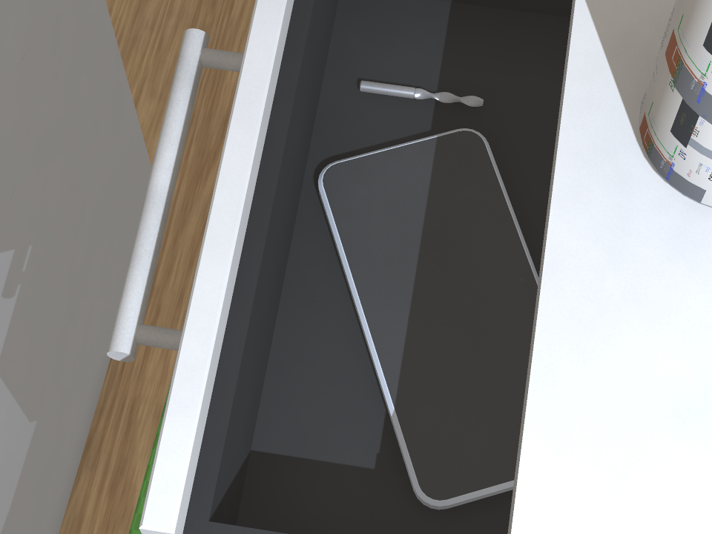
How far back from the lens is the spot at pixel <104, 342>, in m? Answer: 2.033 m.
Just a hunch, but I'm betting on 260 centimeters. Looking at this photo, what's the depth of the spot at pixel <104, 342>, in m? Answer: 2.033 m.
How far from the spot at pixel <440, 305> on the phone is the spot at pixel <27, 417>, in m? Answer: 1.197 m.
